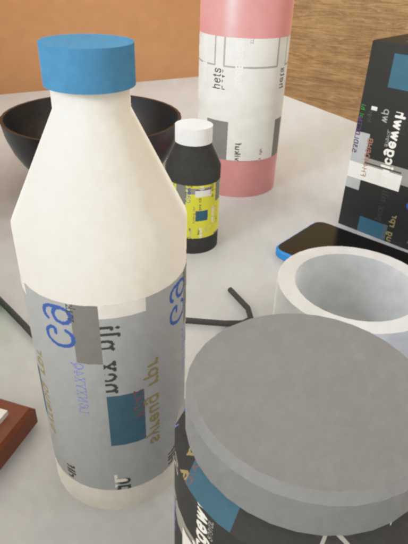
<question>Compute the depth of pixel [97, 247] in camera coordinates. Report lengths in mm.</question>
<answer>Around 167 mm.</answer>
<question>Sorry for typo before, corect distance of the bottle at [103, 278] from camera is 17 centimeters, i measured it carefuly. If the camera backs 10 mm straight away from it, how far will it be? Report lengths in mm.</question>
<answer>180 mm.</answer>
